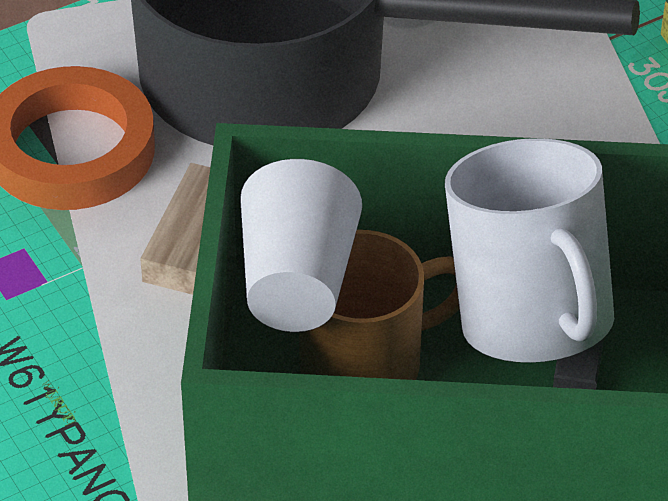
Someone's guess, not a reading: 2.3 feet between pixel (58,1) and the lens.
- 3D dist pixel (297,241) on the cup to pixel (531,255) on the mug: 0.4 feet
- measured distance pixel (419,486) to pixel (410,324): 0.3 feet
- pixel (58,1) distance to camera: 10 feet
